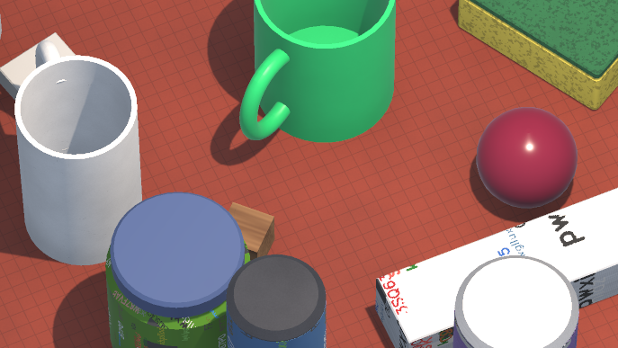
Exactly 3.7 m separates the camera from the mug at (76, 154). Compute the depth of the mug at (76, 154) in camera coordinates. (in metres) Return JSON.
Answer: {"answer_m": 3.7}
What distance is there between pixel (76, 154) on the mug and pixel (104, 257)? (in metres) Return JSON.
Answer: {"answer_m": 0.08}
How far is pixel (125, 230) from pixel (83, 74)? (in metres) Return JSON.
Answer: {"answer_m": 0.12}
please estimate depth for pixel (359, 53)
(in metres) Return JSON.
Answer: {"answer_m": 3.64}
